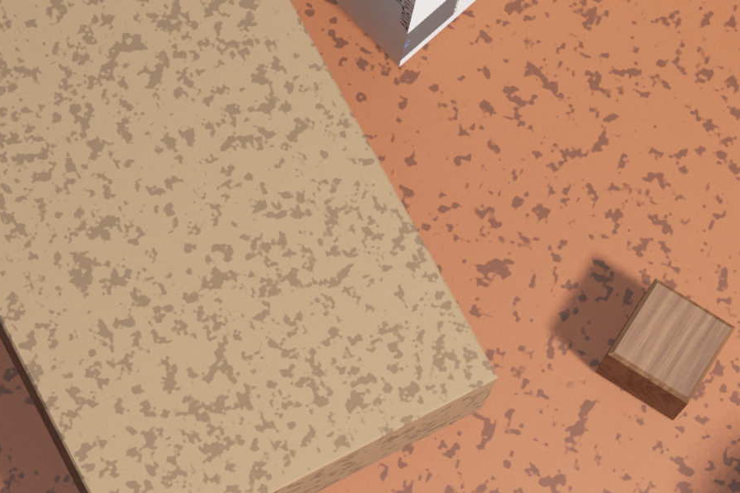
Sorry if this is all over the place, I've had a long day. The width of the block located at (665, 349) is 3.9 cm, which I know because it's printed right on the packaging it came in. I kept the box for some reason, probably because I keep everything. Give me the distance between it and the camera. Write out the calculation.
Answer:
Real span ≈ 3.9 cm (your figure)
Edges: (625, 324), (705, 374)
Span in pixels = √((705 - 625)² + (374 - 324)²) = 94 px
Focal length ≈ 2780 px
Depth = focal length × real span / span in pixels = 2780 × 3.9 / 94 = 115.3 cm
